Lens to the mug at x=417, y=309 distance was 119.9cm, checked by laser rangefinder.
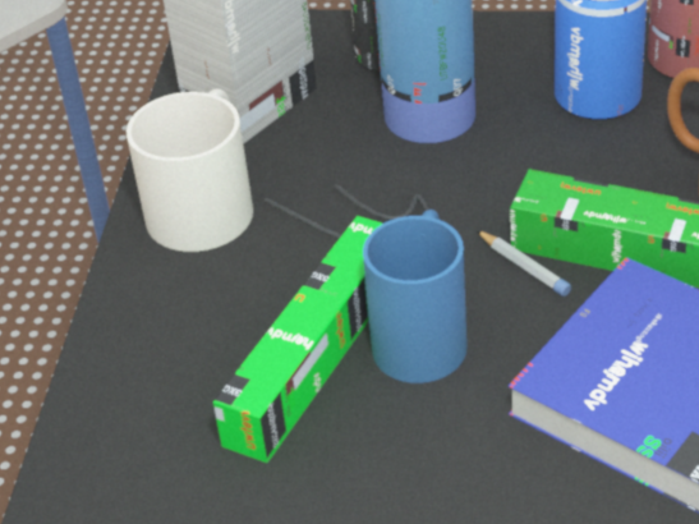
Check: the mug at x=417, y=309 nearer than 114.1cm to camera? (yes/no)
no

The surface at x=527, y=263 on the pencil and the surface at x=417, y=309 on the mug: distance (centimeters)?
17.1cm

